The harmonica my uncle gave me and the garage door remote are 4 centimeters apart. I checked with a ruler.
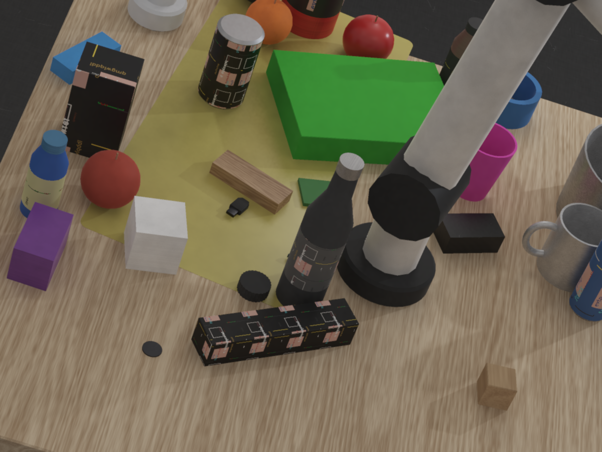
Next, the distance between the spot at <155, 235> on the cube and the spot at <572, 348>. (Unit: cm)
57 centimeters
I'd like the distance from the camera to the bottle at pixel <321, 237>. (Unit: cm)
208 centimeters
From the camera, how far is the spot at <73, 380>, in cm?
198 centimeters
